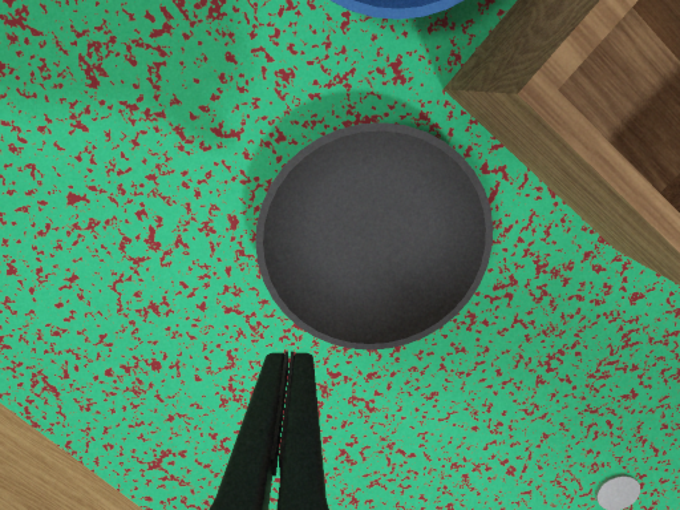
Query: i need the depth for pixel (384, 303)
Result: 224 mm
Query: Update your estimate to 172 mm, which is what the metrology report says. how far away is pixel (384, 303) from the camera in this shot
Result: 172 mm
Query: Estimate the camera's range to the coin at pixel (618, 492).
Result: 213 mm
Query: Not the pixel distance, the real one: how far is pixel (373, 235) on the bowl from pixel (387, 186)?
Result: 17 mm
